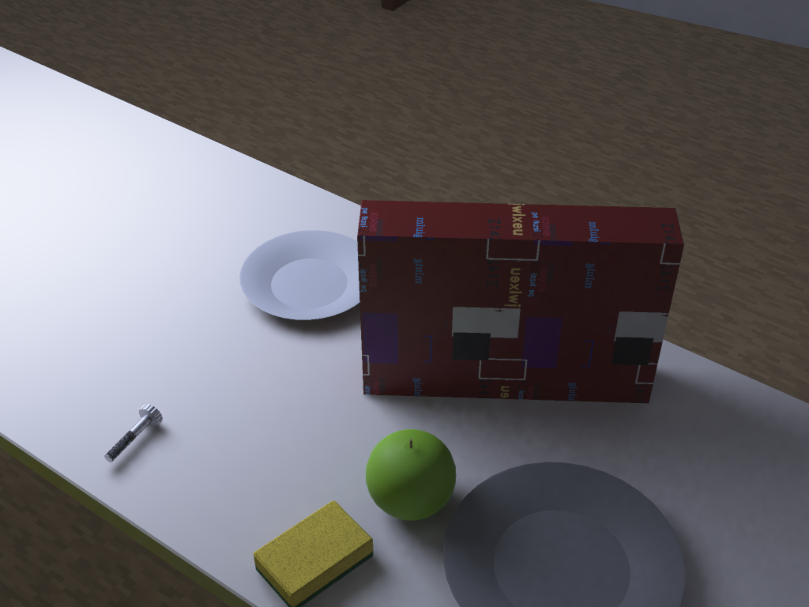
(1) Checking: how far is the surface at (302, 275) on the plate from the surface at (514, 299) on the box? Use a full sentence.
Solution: Measured in 3D, the distance from the surface at (302, 275) on the plate to the surface at (514, 299) on the box is 31.8 cm.
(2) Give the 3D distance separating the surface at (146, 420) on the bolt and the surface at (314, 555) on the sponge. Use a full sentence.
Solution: Measured in 3D, the distance from the surface at (146, 420) on the bolt to the surface at (314, 555) on the sponge is 23.9 cm.
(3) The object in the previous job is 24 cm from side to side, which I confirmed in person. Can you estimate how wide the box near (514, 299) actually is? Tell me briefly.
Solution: For the box near (514, 299), the width is 28.9 cm.
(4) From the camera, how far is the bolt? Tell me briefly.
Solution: The camera is separated from the bolt by 105.7 cm.
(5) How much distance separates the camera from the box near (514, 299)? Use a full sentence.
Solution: The distance from the camera to the box near (514, 299) is 100.5 cm.
